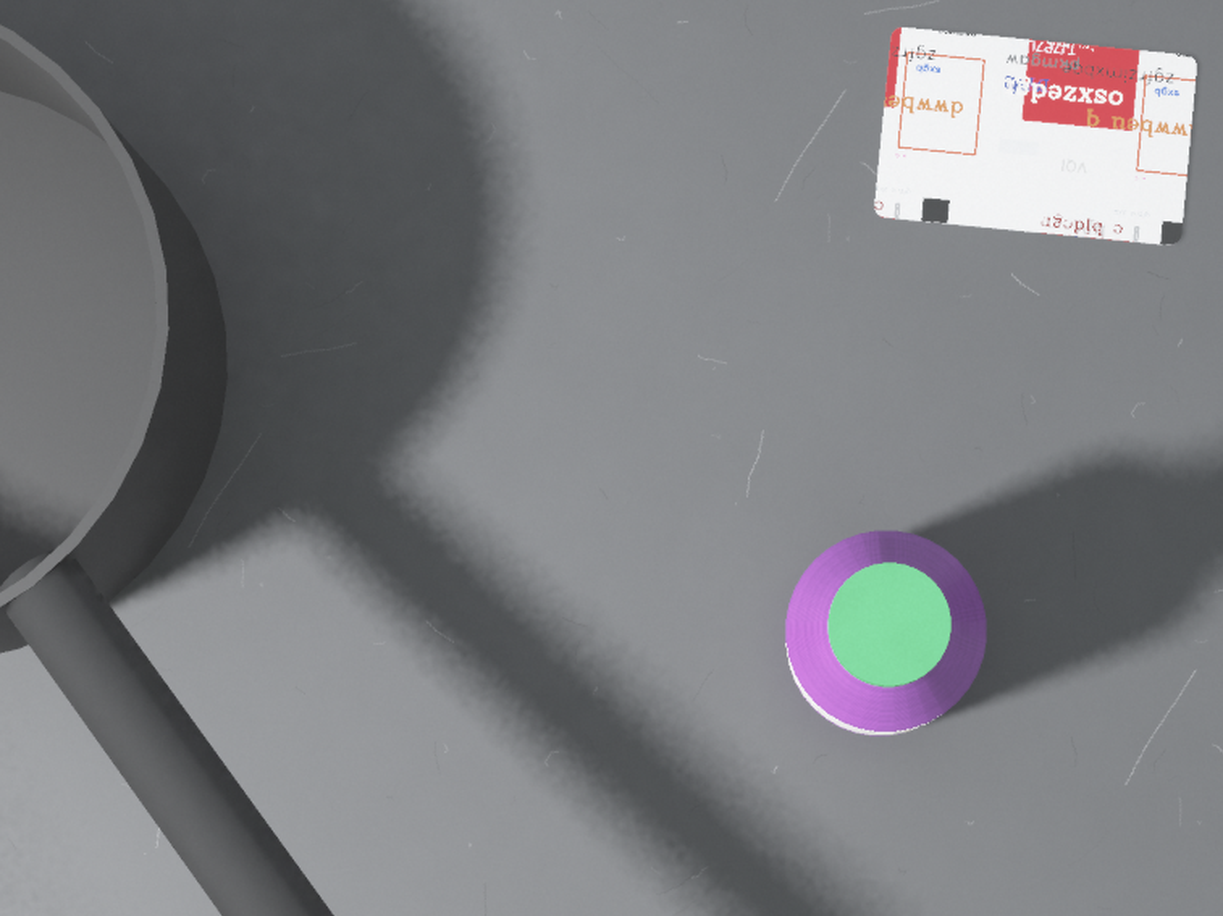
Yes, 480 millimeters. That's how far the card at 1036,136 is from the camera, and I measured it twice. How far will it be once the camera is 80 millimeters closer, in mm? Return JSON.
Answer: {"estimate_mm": 400}
